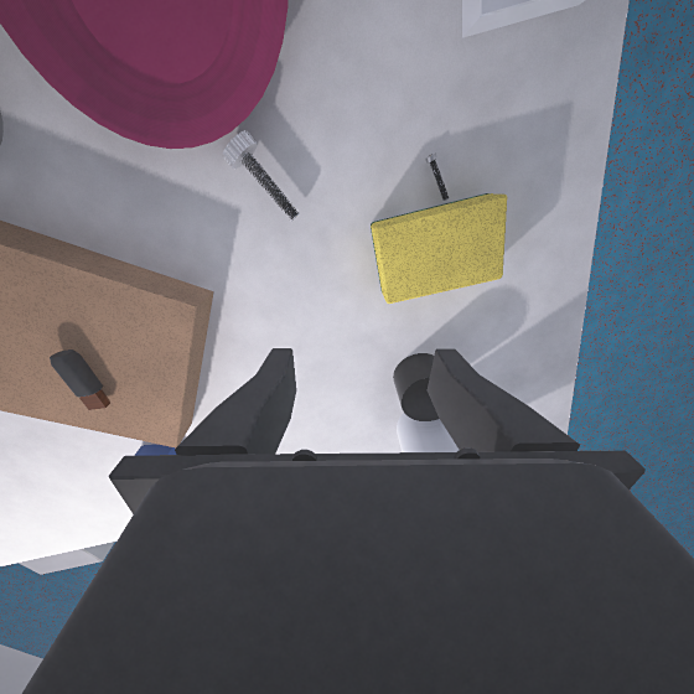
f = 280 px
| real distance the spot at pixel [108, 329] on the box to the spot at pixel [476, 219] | 29.9 centimetres |
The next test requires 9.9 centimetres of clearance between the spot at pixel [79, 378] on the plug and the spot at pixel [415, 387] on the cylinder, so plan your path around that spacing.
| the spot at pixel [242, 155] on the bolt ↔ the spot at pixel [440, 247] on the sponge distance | 15.3 centimetres |
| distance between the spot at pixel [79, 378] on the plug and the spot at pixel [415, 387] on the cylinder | 28.9 centimetres |
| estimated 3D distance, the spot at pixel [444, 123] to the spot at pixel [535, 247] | 12.8 centimetres |
